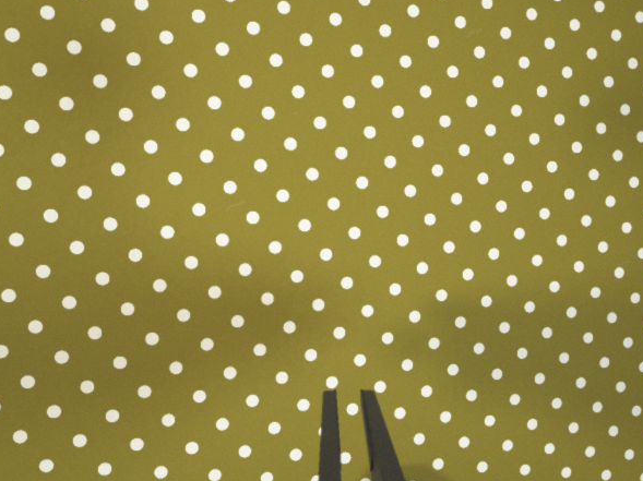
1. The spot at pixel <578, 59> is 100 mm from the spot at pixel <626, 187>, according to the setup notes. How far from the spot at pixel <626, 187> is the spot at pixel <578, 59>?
100 mm
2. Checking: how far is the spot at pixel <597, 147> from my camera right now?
328 mm
